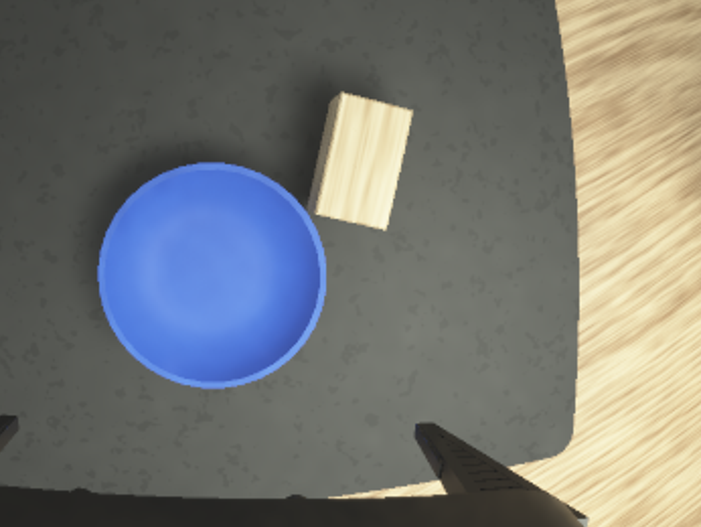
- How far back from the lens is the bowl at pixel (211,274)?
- Around 28.2 centimetres
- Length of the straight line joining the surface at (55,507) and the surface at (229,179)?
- Around 20.6 centimetres
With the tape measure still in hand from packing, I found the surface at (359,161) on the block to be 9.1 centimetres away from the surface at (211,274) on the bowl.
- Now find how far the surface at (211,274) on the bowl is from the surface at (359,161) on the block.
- 9.1 centimetres
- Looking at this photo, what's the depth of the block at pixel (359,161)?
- Around 25.1 centimetres
